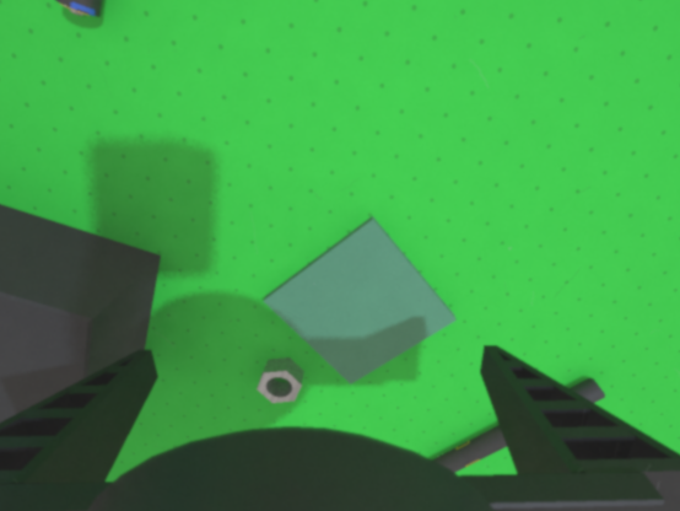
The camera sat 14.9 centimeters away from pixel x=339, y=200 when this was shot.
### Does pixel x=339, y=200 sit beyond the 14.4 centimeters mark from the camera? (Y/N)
Y

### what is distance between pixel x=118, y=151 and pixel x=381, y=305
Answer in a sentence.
It comes to 11.4 centimeters.

